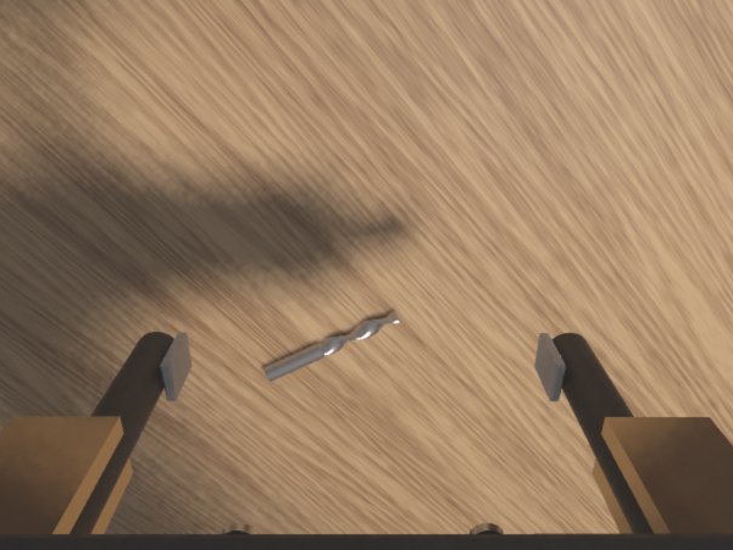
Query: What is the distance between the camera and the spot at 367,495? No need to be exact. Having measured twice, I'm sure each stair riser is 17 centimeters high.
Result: Depth: 32 centimeters.
